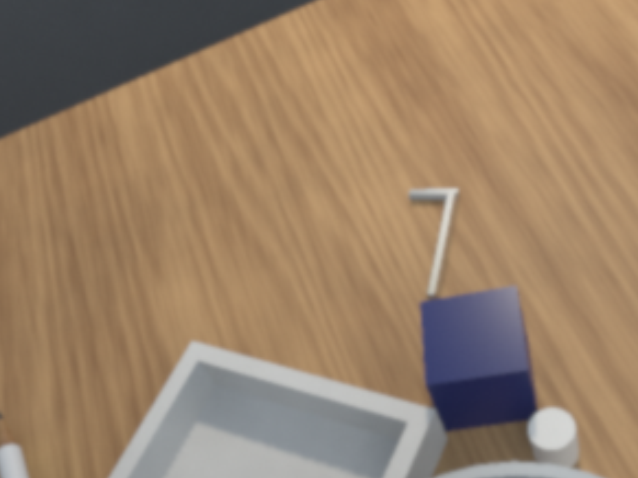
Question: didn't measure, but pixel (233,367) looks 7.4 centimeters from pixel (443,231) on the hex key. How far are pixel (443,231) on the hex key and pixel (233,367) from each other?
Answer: 9.6 centimeters.

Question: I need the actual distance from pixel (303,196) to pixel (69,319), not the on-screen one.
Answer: 10.9 centimeters.

